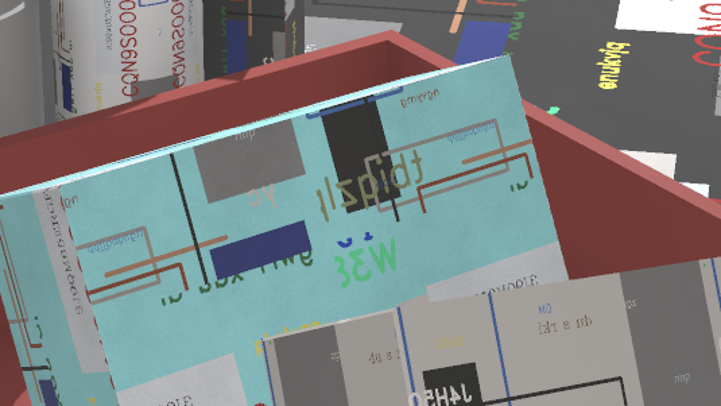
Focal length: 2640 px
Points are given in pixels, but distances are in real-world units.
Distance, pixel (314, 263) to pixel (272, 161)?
1.4 inches
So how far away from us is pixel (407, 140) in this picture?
34.7 inches
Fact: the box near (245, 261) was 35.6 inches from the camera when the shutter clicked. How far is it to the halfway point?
17.8 inches
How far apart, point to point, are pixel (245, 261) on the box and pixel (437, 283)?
3.1 inches
